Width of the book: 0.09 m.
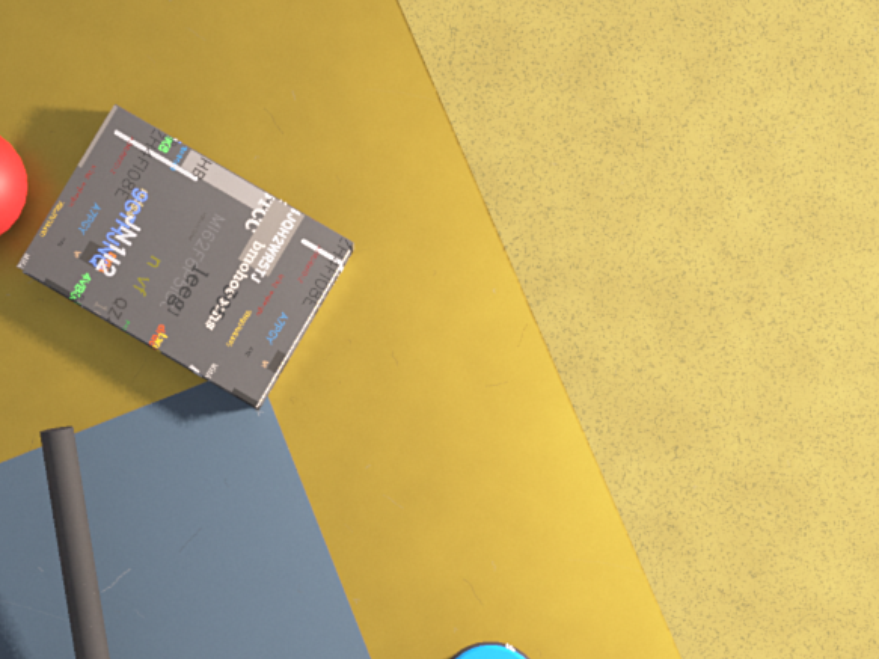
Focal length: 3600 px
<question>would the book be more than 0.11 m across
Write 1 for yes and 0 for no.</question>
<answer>0</answer>
